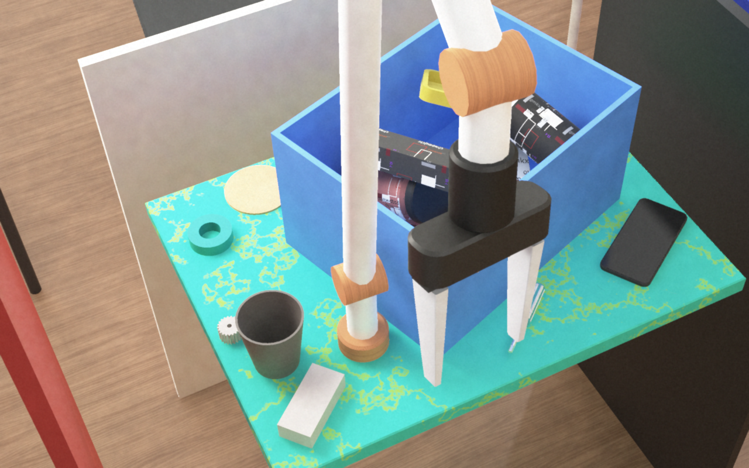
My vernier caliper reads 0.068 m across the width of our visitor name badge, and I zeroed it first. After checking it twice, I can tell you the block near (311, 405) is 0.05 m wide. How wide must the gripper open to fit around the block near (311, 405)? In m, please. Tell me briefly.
0.05 m, as you mentioned.
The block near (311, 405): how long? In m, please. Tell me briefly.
It's 0.1 m long.
